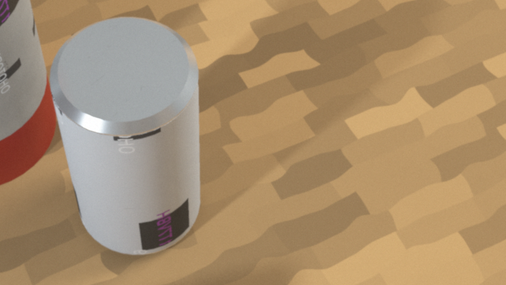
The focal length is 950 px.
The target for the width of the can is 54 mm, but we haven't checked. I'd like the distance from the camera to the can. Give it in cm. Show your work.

Real span ≈ 6.4 cm
Endpoints: (62, 137), (199, 134)
Span in pixels = √((199 − 62)² + (137 − 134)²) = 137 px
Depth = focal length × real span ÷ span in pixels = 950 × 6.4 ÷ 137 = 44.4 cm
